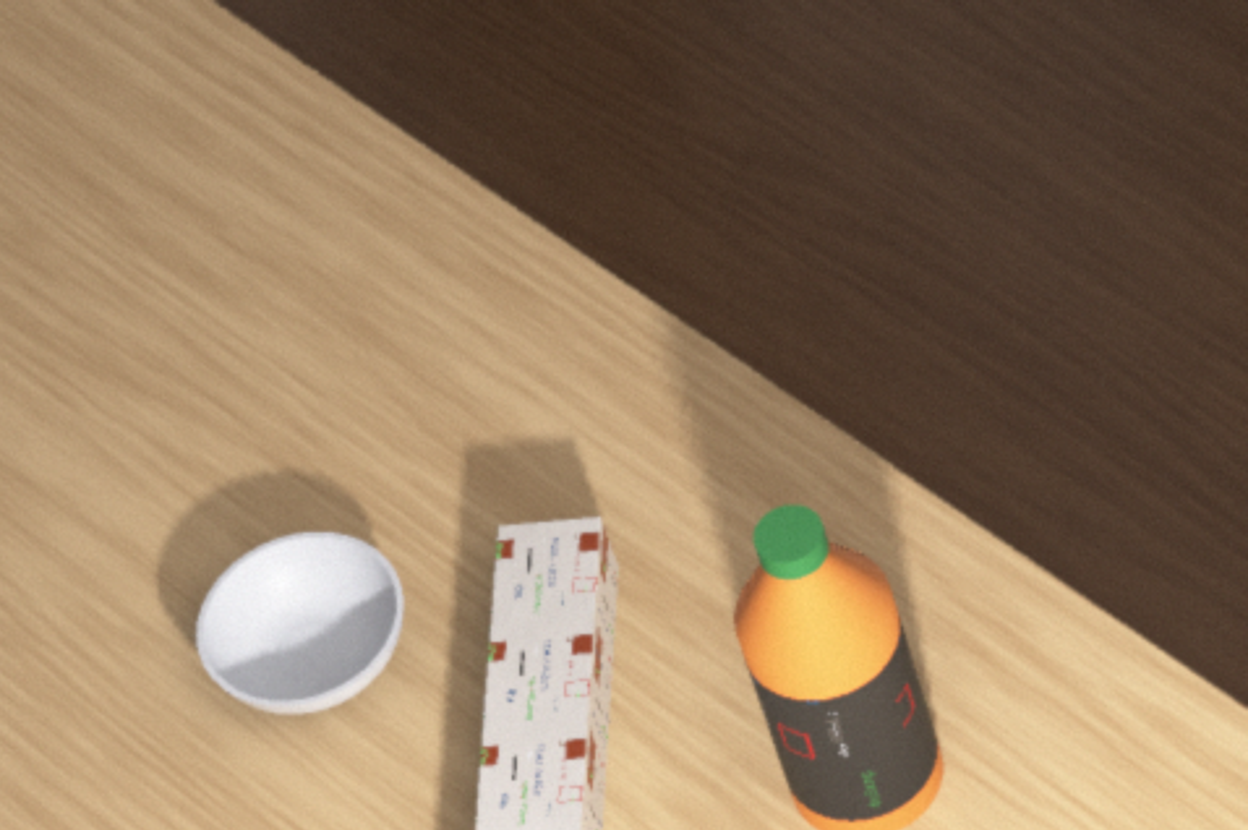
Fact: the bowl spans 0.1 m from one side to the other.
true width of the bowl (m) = 0.1
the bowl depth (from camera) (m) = 3.28
